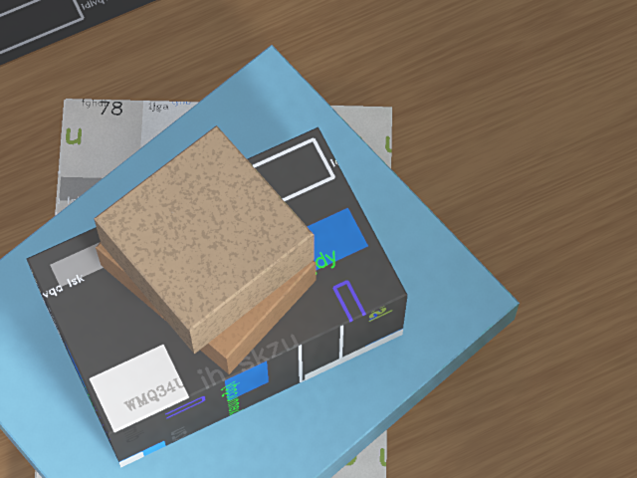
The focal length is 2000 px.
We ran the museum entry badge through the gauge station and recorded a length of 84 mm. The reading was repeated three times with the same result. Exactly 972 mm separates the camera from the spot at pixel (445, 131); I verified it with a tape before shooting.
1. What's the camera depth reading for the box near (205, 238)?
787 mm
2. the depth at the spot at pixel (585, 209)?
958 mm
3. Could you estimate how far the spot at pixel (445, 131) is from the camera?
972 mm
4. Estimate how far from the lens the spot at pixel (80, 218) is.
912 mm
